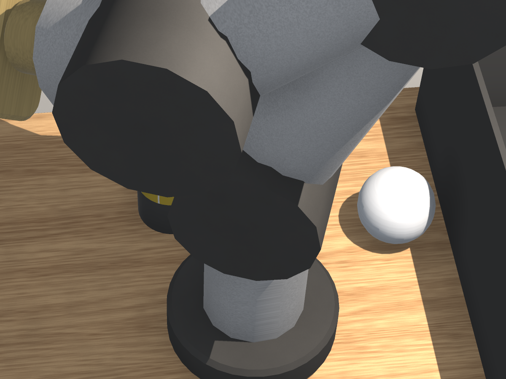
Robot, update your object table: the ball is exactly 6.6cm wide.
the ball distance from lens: 102.6cm
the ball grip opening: 6.6cm
